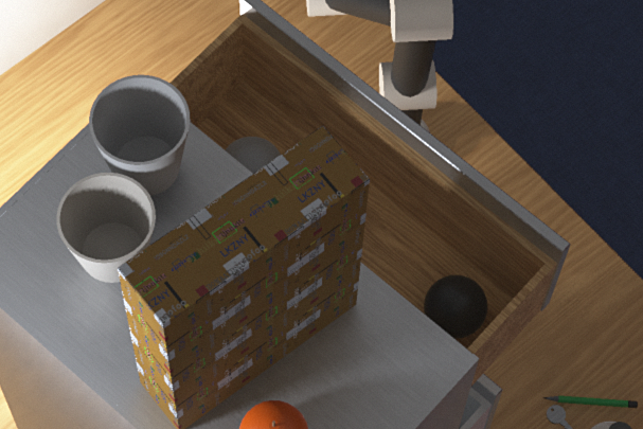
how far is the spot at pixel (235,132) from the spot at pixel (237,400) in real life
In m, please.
0.39m
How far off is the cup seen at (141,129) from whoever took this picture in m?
1.82m
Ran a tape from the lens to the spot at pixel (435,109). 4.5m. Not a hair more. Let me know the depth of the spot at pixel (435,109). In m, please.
4.5m
